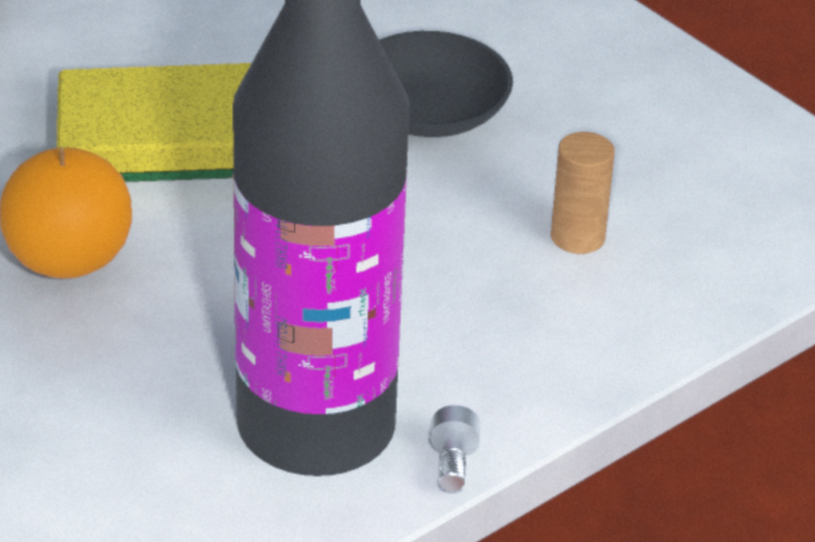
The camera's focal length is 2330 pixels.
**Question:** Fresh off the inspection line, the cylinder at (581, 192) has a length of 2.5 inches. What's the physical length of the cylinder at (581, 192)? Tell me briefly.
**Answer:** The longest visible dimension of the cylinder at (581, 192) is 2.5 inches.

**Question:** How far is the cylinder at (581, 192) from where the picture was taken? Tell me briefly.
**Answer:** The depth of the cylinder at (581, 192) is 45.7 inches.

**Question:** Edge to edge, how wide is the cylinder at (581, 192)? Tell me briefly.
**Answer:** In reality, the cylinder at (581, 192) is 1.1 inches wide.

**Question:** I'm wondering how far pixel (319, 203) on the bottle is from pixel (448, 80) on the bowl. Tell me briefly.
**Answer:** Going straight from pixel (448, 80) on the bowl to pixel (319, 203) on the bottle covers 13.6 inches.

